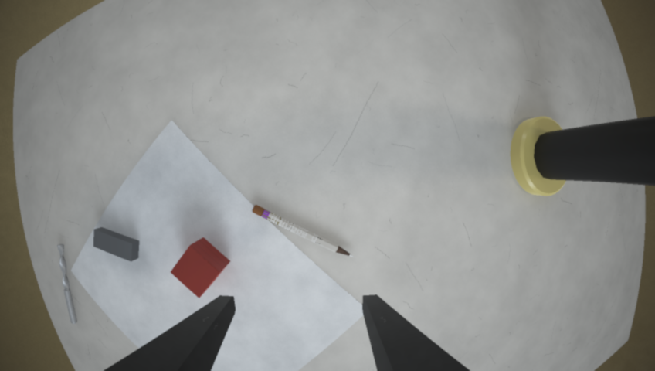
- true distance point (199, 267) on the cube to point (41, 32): 214.1 cm
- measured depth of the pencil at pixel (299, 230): 25.8 cm
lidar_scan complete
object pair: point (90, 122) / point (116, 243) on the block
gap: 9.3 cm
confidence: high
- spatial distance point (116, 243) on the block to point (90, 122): 9.3 cm
